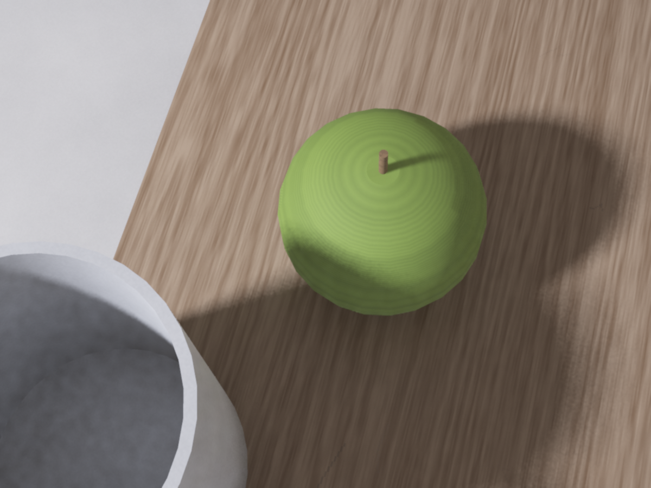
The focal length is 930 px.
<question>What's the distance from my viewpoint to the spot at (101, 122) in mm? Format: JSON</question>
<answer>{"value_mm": 337}</answer>
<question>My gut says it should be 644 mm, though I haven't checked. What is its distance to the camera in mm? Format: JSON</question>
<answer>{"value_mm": 337}</answer>
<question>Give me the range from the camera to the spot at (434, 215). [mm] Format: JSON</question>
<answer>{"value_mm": 258}</answer>
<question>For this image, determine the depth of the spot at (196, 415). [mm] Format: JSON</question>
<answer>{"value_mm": 204}</answer>
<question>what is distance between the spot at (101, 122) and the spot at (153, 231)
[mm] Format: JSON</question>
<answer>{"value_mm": 48}</answer>
